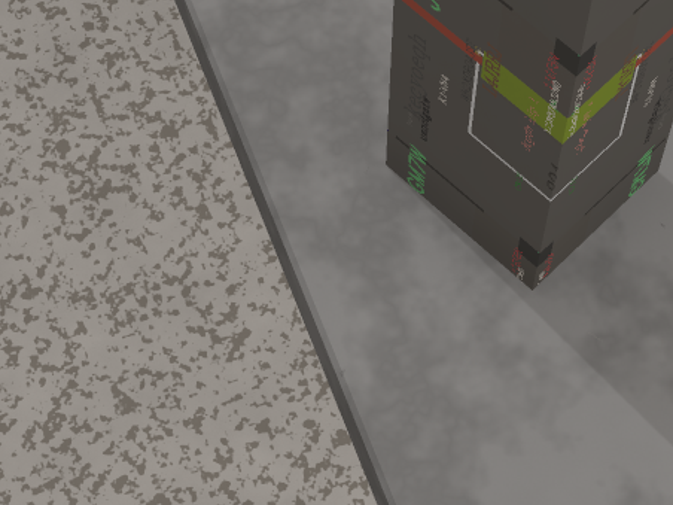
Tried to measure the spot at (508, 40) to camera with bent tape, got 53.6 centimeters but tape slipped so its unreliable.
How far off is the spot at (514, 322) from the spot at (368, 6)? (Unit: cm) The Euclidean distance from the spot at (368, 6) to the spot at (514, 322) measures 14 centimeters.
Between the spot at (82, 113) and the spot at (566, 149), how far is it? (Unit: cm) The 3D distance between the spot at (566, 149) and the spot at (82, 113) comes to 104 centimeters.
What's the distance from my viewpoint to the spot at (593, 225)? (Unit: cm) Along the camera's viewing axis, the spot at (593, 225) is 72.9 centimeters out.
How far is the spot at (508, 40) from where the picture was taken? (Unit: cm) The camera is separated from the spot at (508, 40) by 61.1 centimeters.
